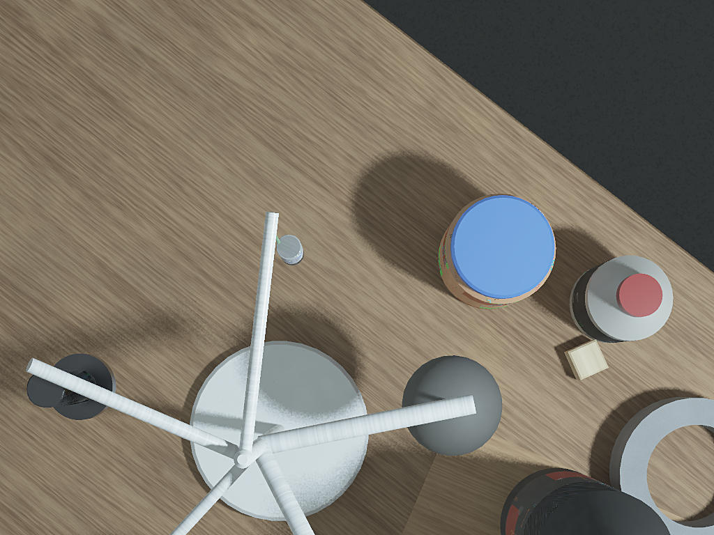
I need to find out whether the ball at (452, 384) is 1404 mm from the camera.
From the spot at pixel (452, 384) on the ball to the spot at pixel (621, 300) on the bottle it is 149 mm.
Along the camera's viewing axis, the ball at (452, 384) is 1018 mm out.
